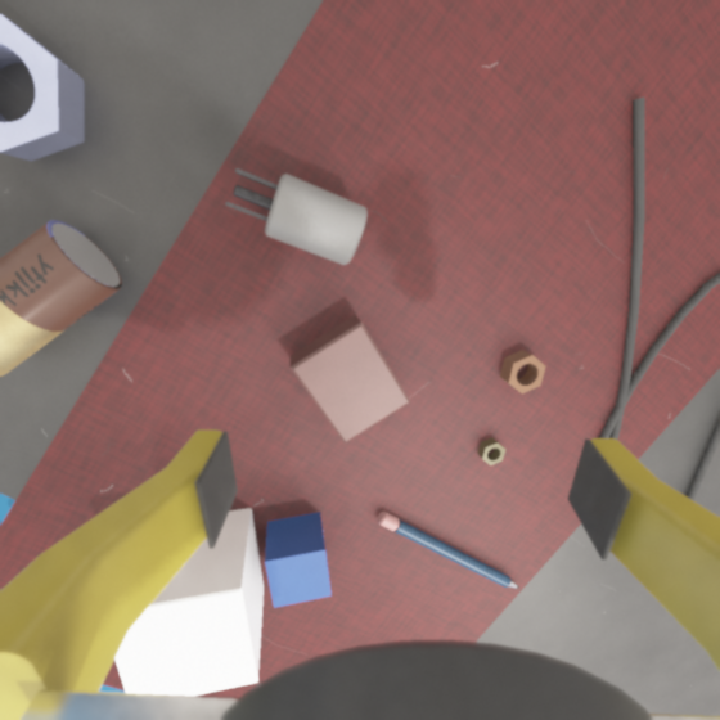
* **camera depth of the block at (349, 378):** 19 cm
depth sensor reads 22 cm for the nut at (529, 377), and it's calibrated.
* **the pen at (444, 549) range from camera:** 24 cm
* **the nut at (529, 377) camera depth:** 22 cm
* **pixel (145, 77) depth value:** 16 cm
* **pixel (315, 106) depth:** 17 cm
